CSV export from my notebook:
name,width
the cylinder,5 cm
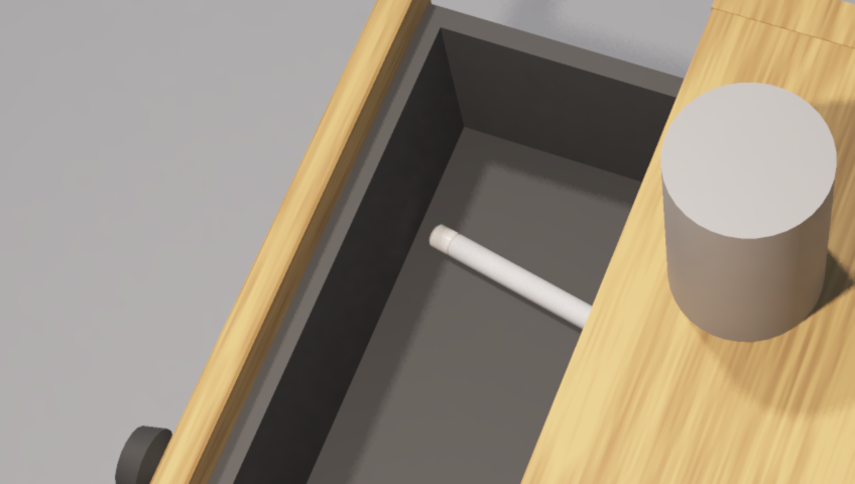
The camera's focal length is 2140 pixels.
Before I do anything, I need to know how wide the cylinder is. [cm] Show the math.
Physical size ≈ 5.0 cm (your figure)
So the width is 5.0 cm.
